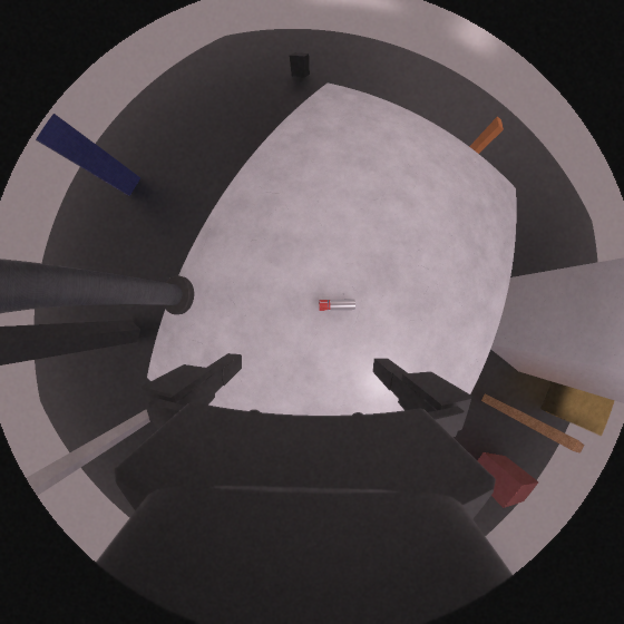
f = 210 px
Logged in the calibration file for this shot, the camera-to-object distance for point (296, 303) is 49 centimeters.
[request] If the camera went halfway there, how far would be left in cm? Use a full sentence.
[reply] Going by the figure you gave, it's 24.5 centimeters.
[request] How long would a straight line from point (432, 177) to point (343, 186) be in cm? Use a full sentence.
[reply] The distance from point (432, 177) to point (343, 186) is 31.2 centimeters.
